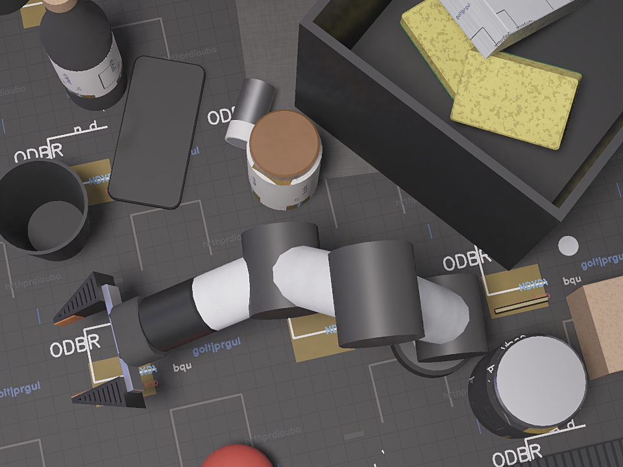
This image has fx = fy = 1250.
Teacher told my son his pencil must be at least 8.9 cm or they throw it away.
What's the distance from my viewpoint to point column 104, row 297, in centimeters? 103.2
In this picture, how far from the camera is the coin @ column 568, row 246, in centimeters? 119.5
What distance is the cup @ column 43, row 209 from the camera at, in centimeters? 118.5
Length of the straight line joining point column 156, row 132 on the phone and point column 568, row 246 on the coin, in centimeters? 40.7
